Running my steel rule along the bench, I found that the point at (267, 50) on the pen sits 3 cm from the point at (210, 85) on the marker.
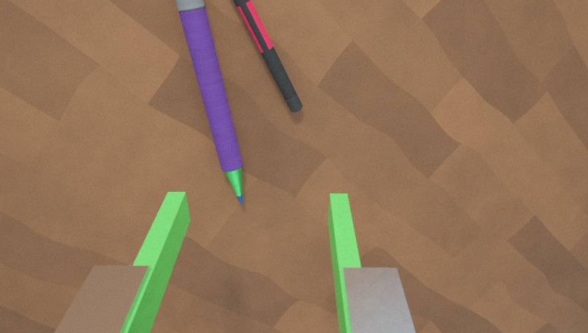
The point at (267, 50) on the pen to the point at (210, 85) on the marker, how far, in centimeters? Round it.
3 cm

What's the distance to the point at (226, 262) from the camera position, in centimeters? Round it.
That's 24 cm.

